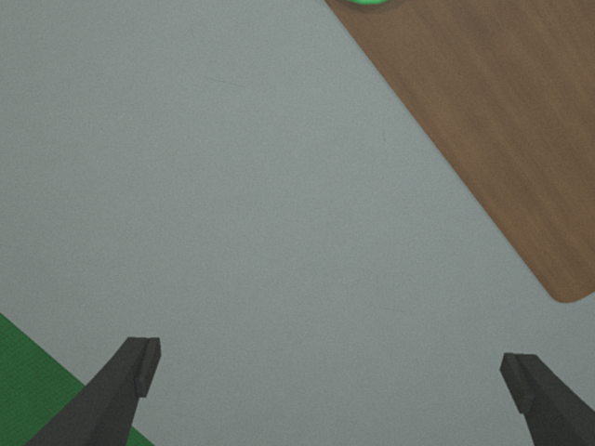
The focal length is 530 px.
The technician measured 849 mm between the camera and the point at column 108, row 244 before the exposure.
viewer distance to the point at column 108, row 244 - 849 mm
